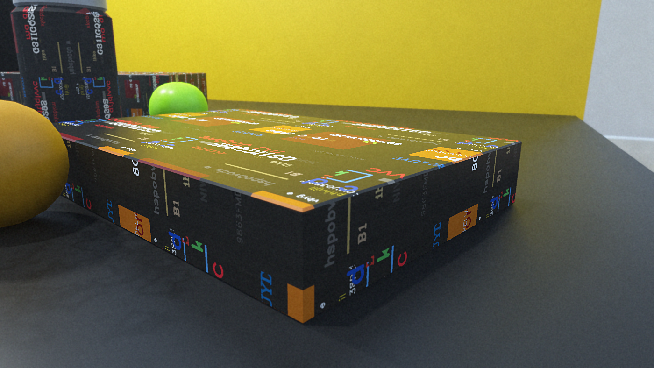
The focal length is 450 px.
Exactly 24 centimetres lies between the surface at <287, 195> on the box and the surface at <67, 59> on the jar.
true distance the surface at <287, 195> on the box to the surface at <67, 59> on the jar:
24 centimetres.
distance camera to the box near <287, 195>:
11 centimetres.
